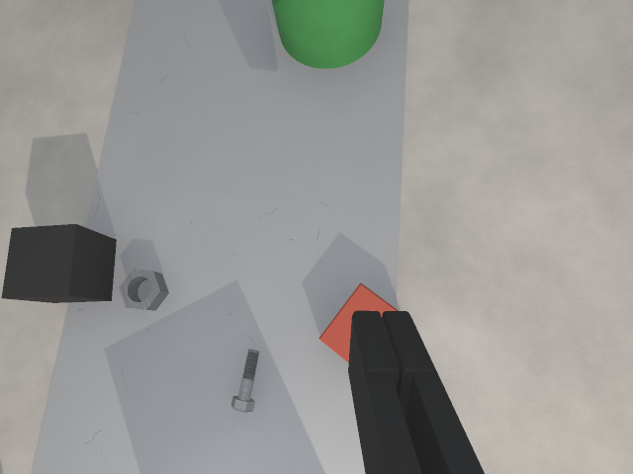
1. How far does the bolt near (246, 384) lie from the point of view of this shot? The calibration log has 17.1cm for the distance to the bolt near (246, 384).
17.1cm.
